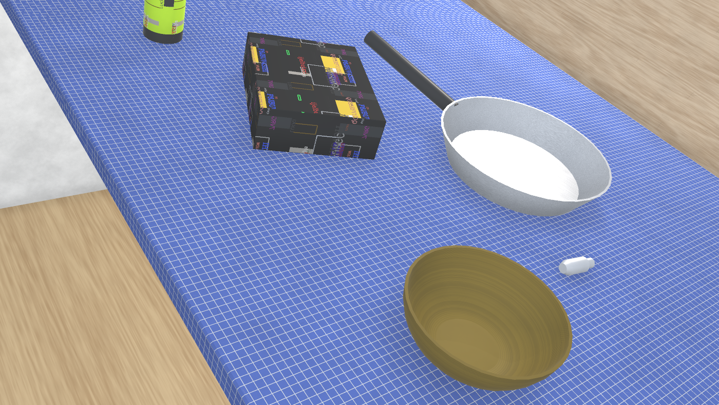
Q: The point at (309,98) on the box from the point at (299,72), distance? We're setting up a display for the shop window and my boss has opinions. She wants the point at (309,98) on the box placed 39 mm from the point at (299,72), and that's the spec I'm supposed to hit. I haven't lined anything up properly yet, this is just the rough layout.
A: Approx. 64 mm.
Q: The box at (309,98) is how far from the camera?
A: Approx. 805 mm.
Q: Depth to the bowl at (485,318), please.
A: Approx. 659 mm.
